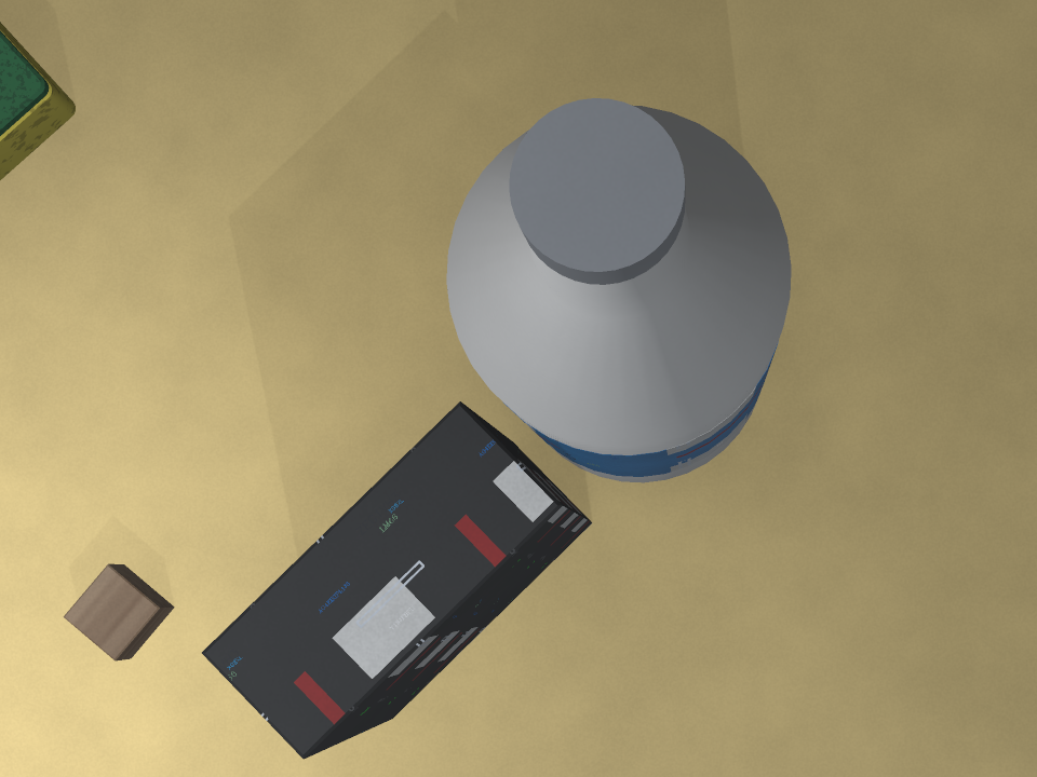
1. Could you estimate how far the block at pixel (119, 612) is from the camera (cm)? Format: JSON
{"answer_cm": 66.6}
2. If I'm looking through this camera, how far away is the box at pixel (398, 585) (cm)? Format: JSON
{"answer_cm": 52.9}
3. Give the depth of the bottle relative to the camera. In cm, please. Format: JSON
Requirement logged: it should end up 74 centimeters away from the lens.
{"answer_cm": 41.8}
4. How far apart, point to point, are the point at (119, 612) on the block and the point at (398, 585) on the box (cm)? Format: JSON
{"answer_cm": 17}
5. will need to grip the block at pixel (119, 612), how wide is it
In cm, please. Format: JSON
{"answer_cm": 2.3}
